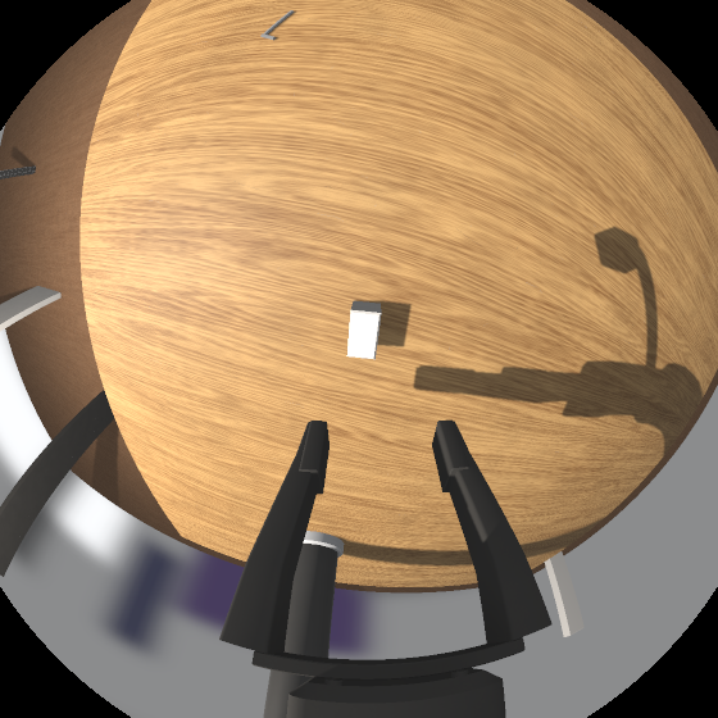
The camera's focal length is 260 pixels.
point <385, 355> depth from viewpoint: 20 centimeters
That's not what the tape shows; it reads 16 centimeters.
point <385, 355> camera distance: 16 centimeters
